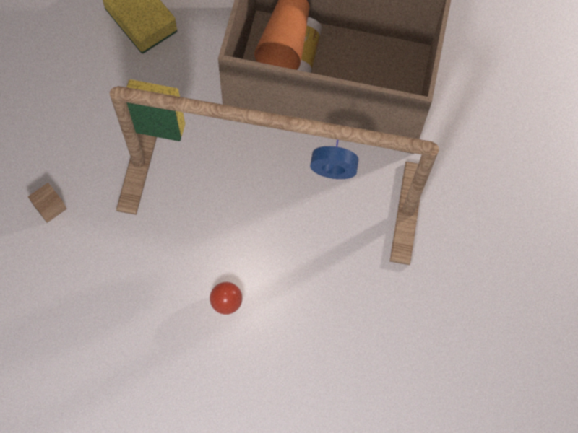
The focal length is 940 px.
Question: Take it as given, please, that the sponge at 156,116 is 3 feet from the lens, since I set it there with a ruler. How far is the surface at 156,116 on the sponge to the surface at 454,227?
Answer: 1 foot

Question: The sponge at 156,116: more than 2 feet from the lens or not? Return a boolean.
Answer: true

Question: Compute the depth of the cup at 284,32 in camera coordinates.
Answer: 3 feet

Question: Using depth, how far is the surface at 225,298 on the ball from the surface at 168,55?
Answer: 1 foot

